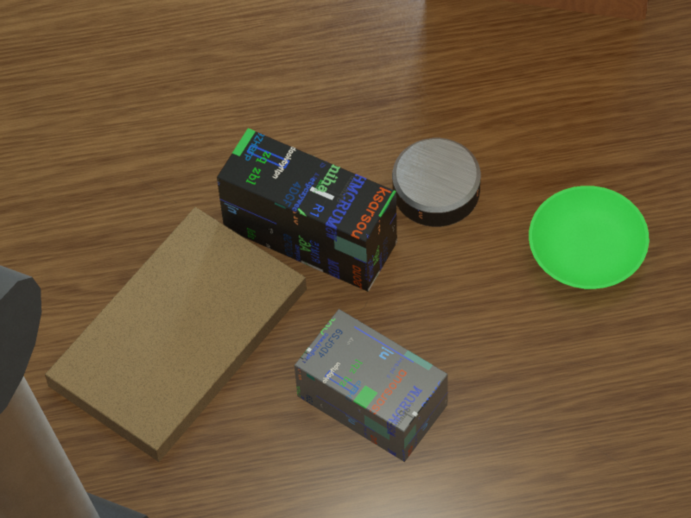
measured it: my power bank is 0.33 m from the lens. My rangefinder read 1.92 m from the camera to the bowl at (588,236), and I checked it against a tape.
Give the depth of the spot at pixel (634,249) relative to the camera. That's 1.91 m.
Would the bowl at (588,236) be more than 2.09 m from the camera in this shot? No
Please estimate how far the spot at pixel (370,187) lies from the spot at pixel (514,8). I get 0.26 m.
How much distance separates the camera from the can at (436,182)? 1.92 m.
